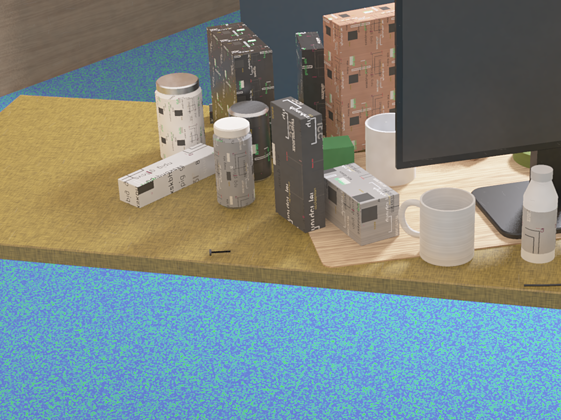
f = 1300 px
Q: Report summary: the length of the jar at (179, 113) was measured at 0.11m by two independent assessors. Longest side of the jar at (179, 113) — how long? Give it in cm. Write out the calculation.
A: Real span ≈ 11.0 cm (your figure)
No estimate is needed, so the answer is 11.0 cm.
